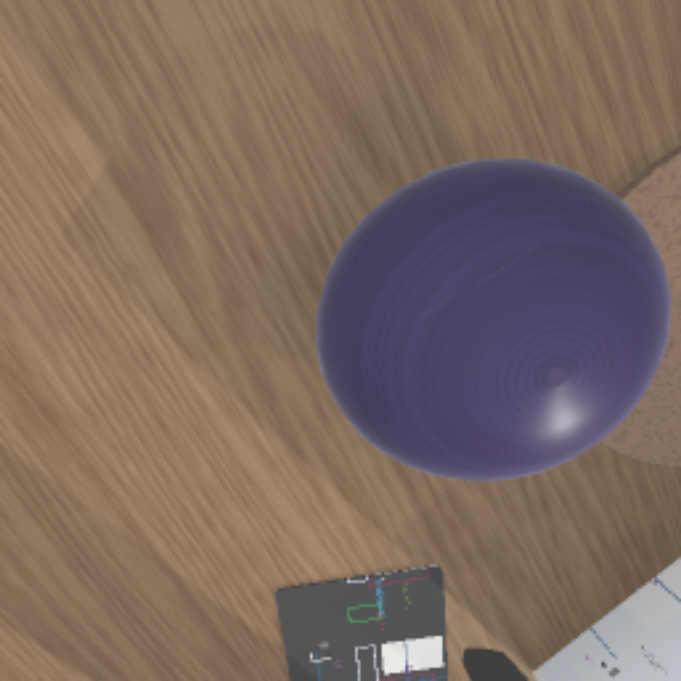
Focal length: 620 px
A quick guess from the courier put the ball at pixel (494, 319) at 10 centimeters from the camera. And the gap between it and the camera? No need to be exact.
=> Approximately 11 centimeters.
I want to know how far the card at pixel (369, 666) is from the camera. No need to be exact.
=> Maybe 21 centimeters.
